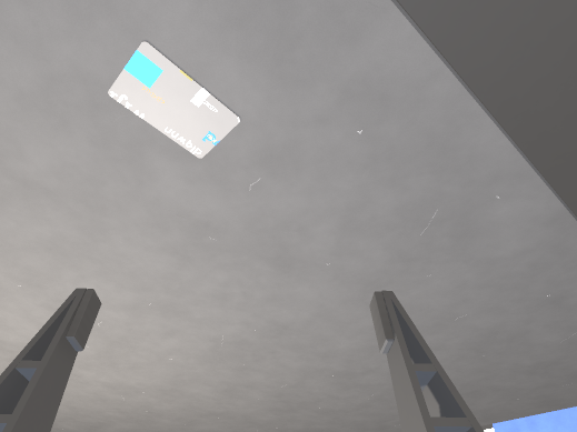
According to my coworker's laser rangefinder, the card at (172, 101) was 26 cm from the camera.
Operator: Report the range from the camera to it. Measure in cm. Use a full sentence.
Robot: Measured from the camera, the card at (172, 101) is 26 cm away.
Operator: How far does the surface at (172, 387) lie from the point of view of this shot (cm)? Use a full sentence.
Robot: The surface at (172, 387) sits 67.2 cm from the camera.
